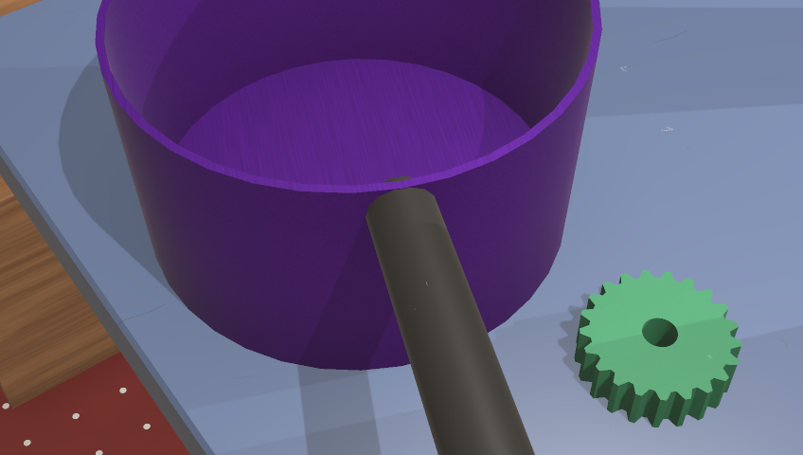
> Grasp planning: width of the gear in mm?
54 mm
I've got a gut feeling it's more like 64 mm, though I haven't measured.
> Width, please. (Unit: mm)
54 mm
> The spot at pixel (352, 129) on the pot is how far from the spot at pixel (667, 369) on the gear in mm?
169 mm
